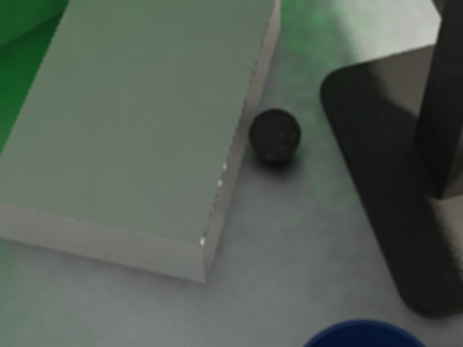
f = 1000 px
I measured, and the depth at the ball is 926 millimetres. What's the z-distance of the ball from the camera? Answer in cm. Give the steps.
Distance ≈ 92.6 cm (from the question)
So the depth is 92.6 cm.
